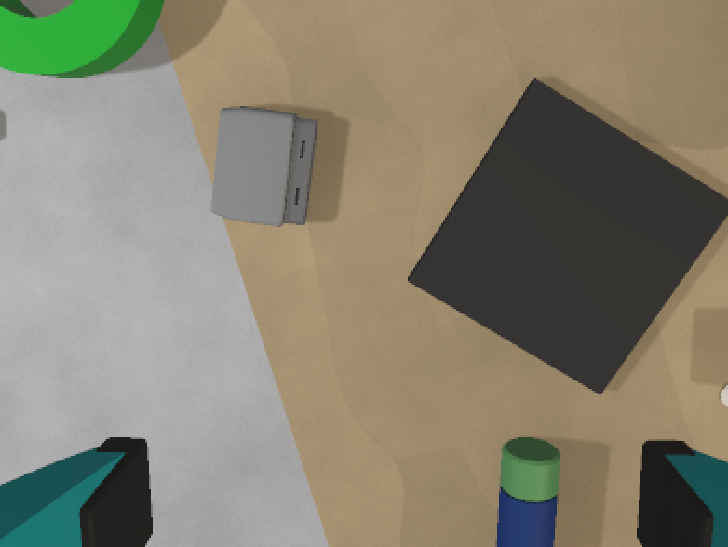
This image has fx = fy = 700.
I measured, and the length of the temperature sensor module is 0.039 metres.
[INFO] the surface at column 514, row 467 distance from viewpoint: 0.22 metres.
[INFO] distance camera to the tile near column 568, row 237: 0.214 metres.
